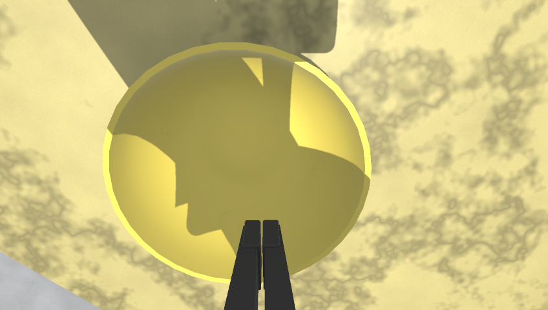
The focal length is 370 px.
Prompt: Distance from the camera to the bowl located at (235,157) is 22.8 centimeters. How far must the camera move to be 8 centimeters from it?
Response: 14.8 centimeters

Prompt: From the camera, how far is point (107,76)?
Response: 21.1 centimeters

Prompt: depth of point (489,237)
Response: 26 centimeters

